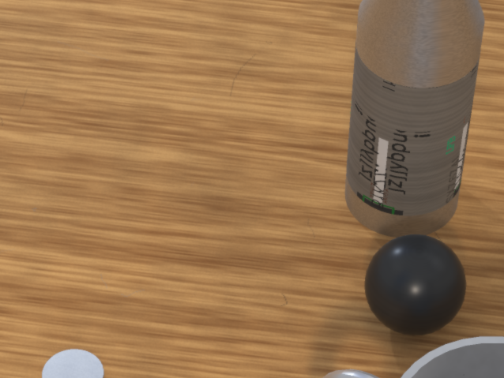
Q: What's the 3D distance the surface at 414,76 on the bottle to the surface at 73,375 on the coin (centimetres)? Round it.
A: 19 cm.
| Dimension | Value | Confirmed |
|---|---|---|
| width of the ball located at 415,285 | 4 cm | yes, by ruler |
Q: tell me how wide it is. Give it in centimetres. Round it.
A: 4 cm.
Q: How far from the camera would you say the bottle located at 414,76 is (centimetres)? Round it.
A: 67 cm.
